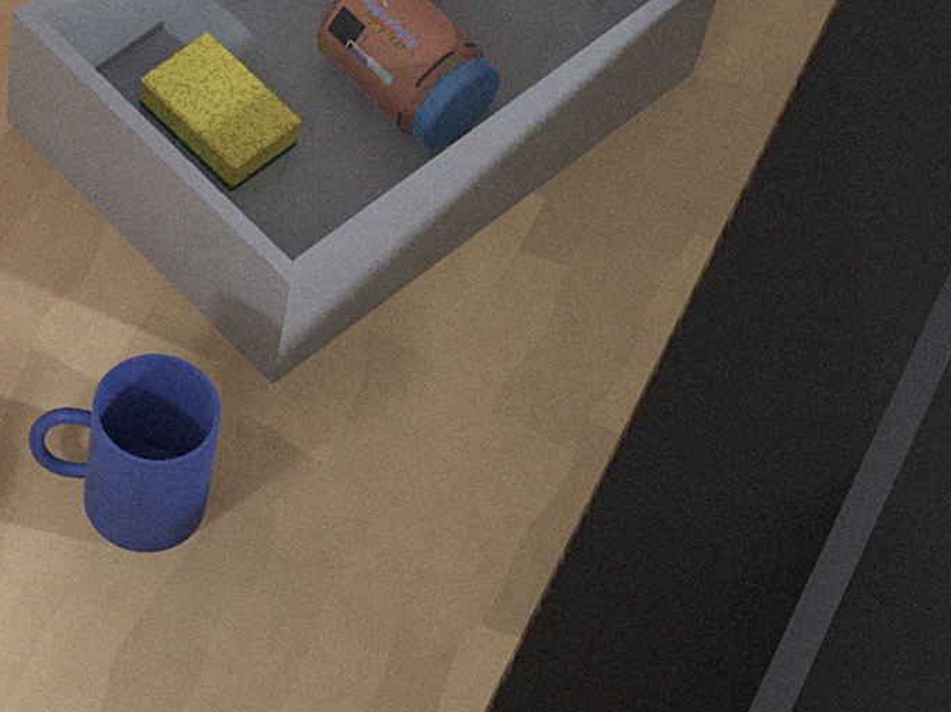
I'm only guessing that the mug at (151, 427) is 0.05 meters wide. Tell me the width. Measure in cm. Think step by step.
Depth ~ 237.0 cm
Edges: (85, 502), (214, 390)
Apparent size = sqrt((214 - 85)**2 + (502 - 390)**2) = 171 px
Focal length ~ 3910 px
Real size = depth * apparent size / focal length = 237.0 * 171 / 3910 = 10.4 cm
